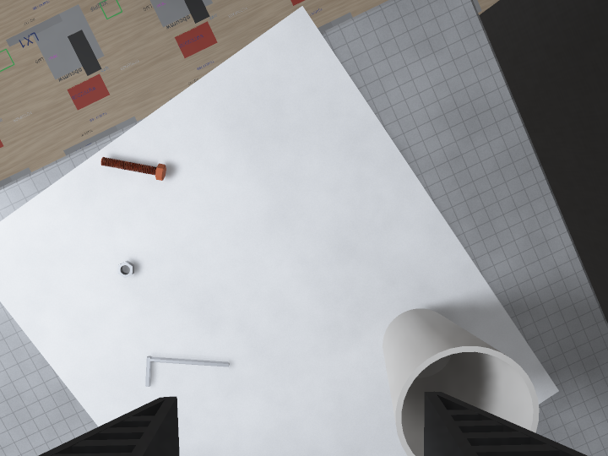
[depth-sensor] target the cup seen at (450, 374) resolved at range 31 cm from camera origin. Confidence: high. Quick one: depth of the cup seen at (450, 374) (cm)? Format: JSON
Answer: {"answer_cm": 31}
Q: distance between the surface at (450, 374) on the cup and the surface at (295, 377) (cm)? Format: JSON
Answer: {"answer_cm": 8}
